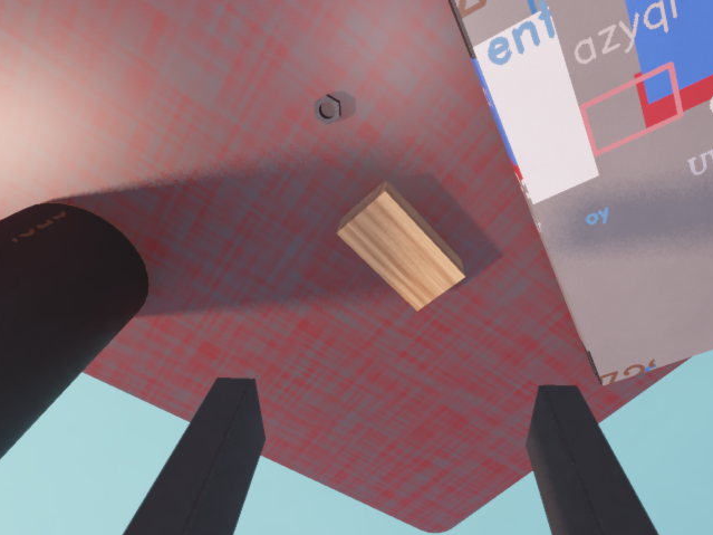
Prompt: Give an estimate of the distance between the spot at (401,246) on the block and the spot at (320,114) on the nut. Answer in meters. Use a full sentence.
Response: The 3D distance between the spot at (401,246) on the block and the spot at (320,114) on the nut comes to 0.062 m.

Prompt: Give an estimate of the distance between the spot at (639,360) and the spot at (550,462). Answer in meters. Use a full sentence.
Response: As the crow flies, the spot at (639,360) to the spot at (550,462) is 0.146 m.

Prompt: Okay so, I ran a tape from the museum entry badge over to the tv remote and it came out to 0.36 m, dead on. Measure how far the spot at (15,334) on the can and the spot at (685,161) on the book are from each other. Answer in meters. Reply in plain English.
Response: Straight-line distance, the spot at (15,334) on the can to the spot at (685,161) on the book: 0.247 m.

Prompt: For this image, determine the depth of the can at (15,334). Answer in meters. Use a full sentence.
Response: Measured from the camera, the can at (15,334) is 0.154 m away.

